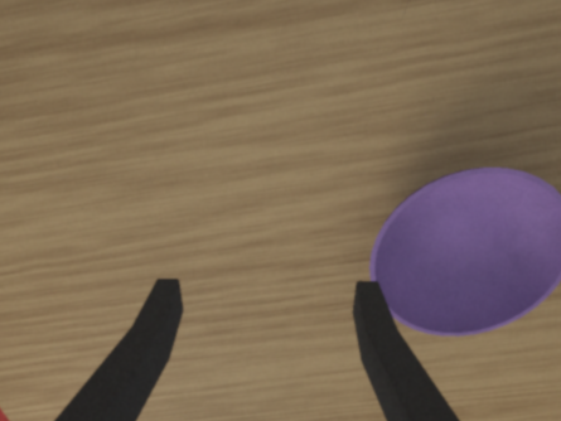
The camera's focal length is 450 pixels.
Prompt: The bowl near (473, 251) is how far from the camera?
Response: 0.284 meters

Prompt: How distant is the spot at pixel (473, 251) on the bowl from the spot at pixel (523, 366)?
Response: 0.123 meters

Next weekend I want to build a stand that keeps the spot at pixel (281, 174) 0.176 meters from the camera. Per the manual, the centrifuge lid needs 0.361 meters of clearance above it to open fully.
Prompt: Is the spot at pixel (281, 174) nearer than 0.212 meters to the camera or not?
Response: nope

